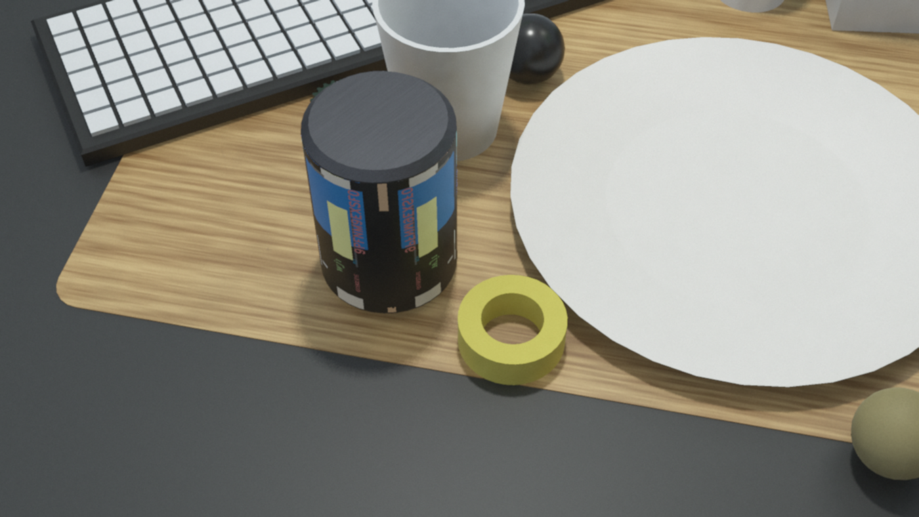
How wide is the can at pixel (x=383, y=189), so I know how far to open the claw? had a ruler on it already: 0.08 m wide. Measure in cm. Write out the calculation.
True size = 8.0 cm (your figure)
No estimate is needed, so the answer is 8.0 cm.
